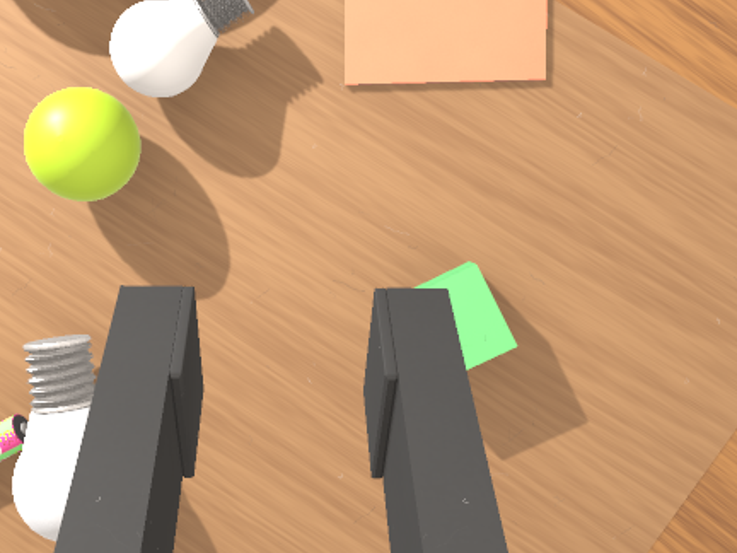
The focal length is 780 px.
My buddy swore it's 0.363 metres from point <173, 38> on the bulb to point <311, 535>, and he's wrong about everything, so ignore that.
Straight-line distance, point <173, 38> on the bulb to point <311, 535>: 0.2 metres.
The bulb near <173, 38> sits 0.271 metres from the camera.
